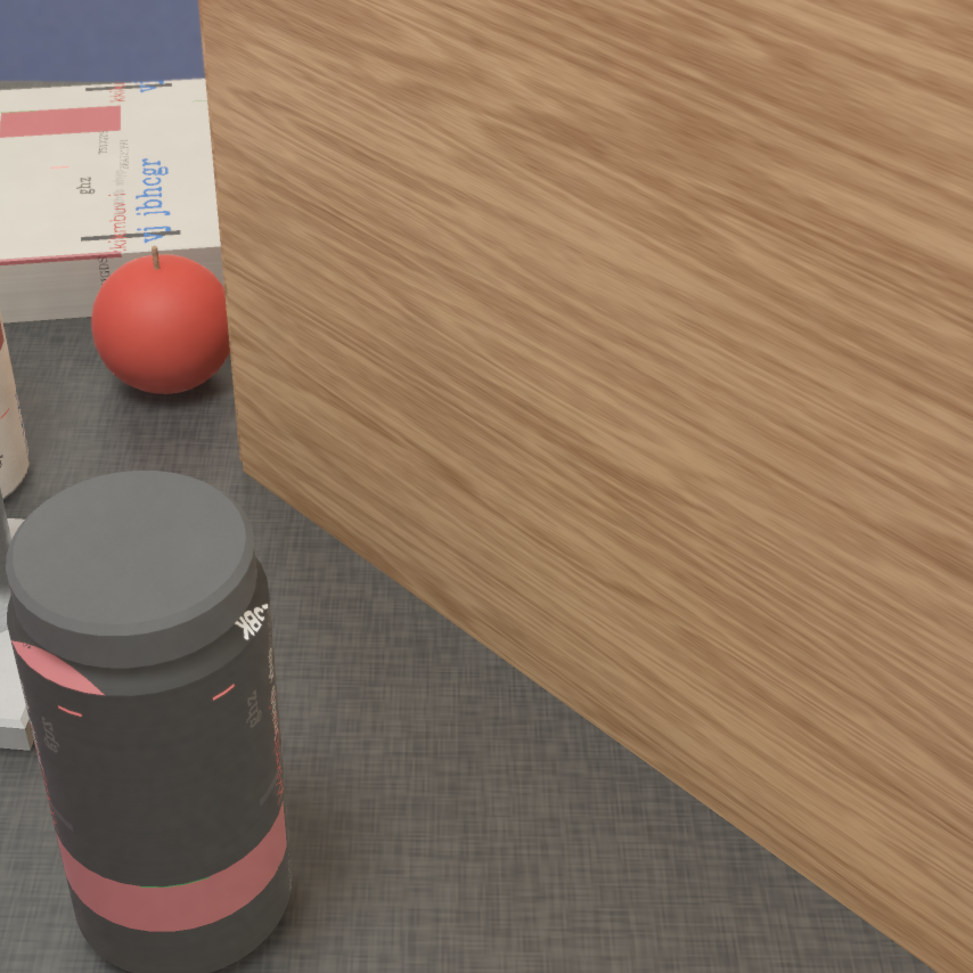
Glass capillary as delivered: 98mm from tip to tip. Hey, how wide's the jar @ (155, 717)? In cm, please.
Around 6.5 cm.
